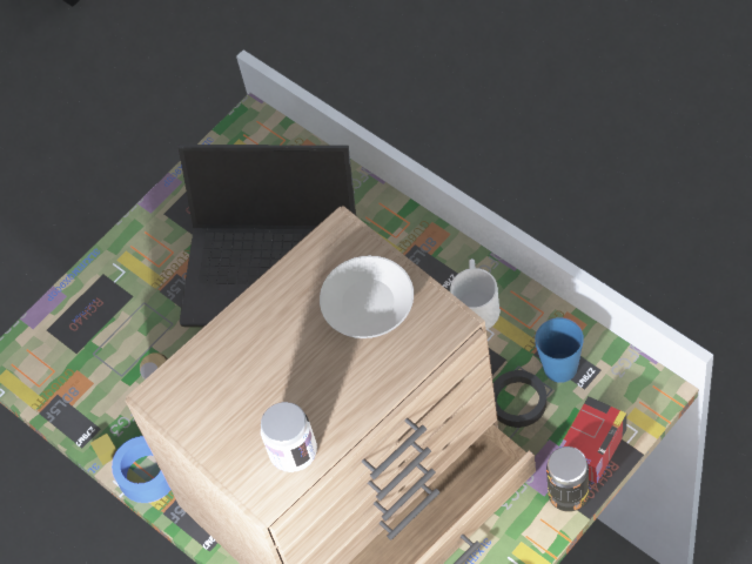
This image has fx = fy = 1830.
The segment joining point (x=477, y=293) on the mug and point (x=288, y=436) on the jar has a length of 77cm.
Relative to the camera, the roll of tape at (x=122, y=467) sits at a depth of 322cm.
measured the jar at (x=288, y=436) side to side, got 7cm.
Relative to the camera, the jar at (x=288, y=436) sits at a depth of 265cm.
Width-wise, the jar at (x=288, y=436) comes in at 7cm.
